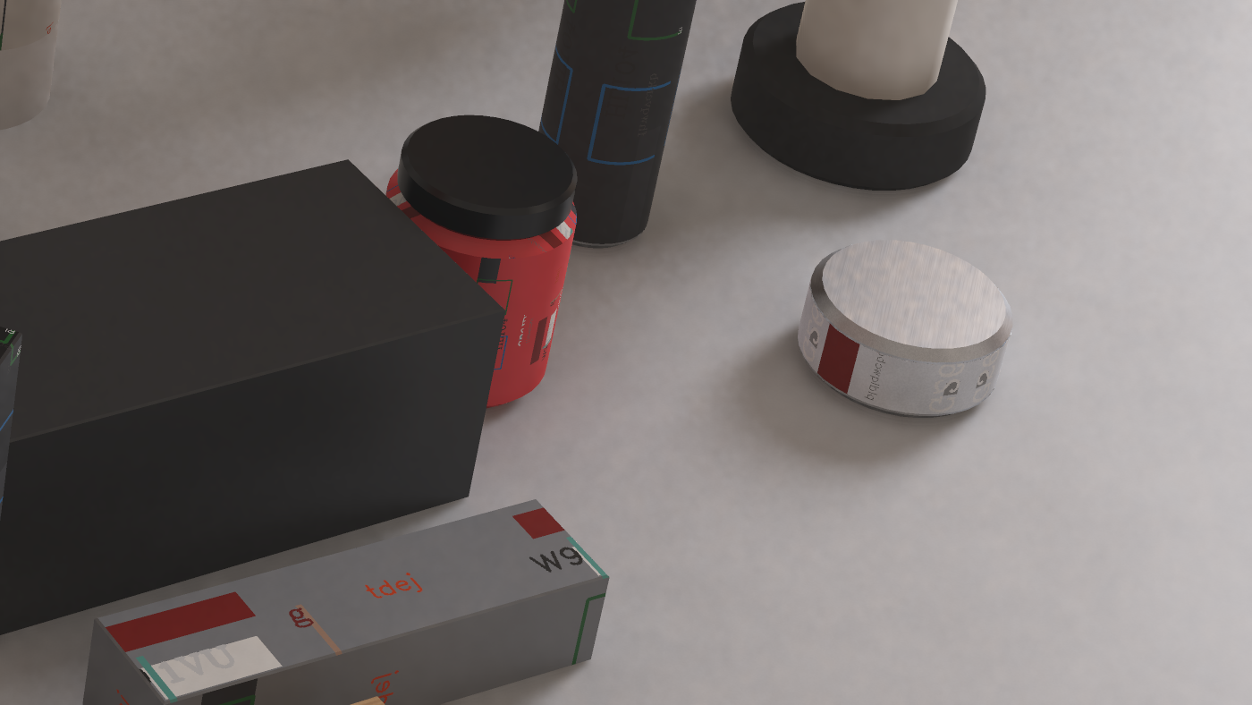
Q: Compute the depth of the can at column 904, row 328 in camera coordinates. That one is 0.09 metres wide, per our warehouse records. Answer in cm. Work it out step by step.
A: Real size ~ 9.0 cm (from the question)
Edges: (805, 300), (1004, 357)
Apparent size = sqrt((1004 - 805)**2 + (357 - 300)**2) = 207 px
Focal length ~ 4180 px
Distance = focal length * real size / apparent size = 4180 * 9.0 / 207 = 181.7 cm
